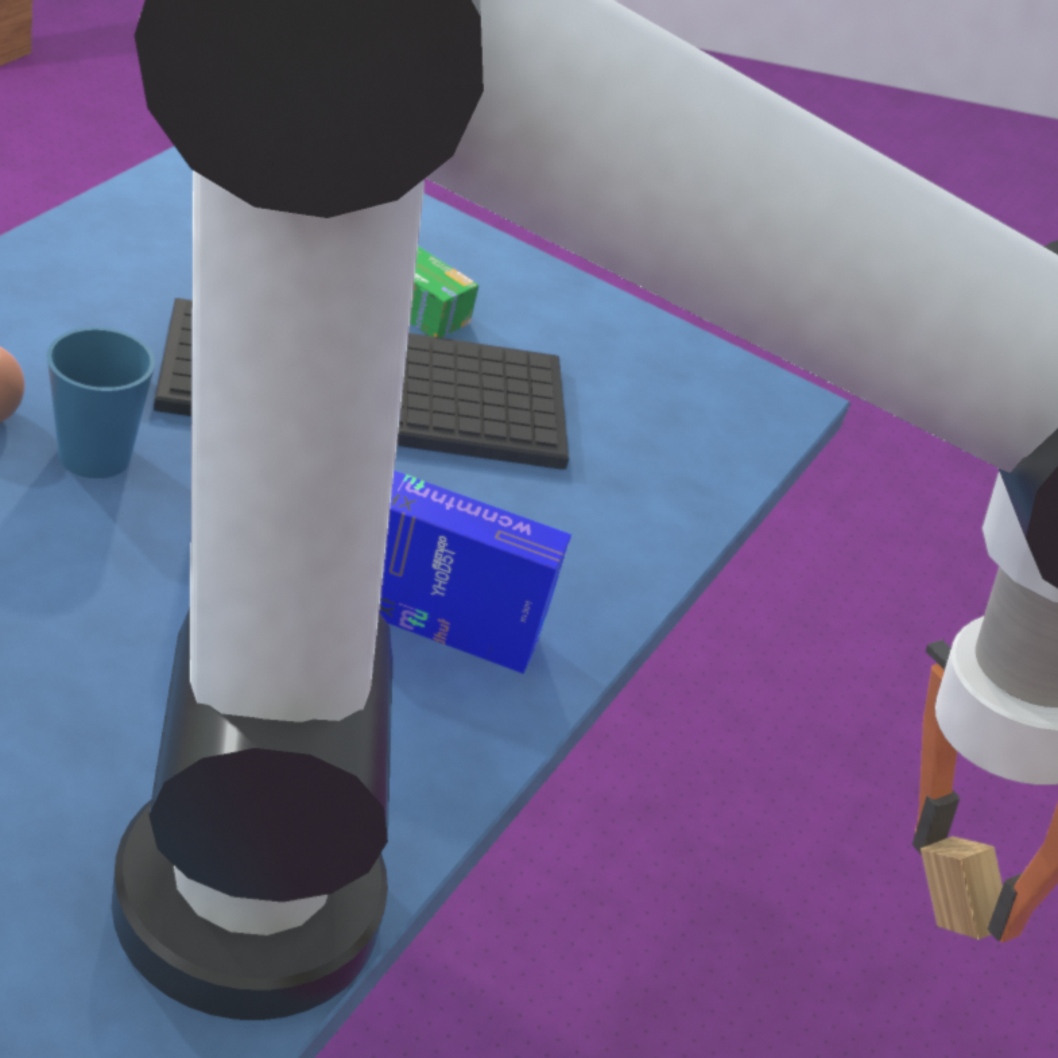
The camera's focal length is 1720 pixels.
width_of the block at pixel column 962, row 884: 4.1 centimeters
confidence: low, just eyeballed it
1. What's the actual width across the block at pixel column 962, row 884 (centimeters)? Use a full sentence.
The block at pixel column 962, row 884 has a width of 3.6 centimeters.
